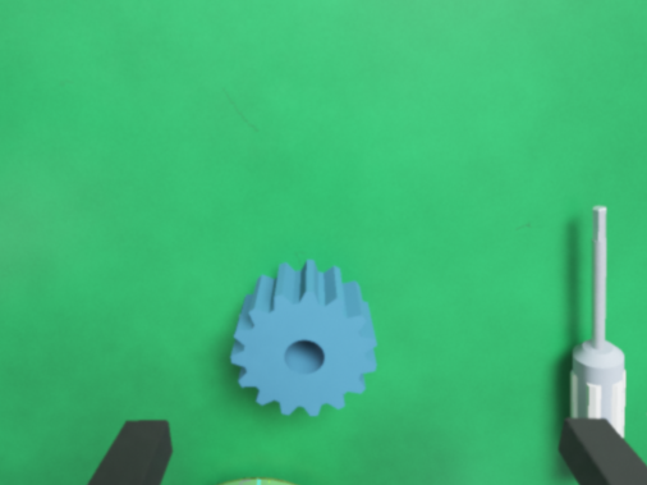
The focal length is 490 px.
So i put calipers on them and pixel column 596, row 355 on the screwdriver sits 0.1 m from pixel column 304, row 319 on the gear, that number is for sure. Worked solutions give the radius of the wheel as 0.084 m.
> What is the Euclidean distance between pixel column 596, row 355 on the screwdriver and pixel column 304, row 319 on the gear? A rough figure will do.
0.1 m
